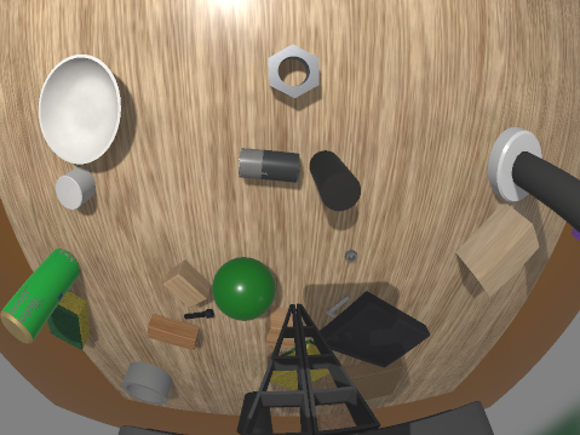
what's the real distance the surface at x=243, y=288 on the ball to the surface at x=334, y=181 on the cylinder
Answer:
12.7 cm
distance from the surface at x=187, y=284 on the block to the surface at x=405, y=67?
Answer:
30.8 cm
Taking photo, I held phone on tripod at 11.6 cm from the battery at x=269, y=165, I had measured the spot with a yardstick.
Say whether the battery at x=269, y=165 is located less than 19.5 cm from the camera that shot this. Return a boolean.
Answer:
True
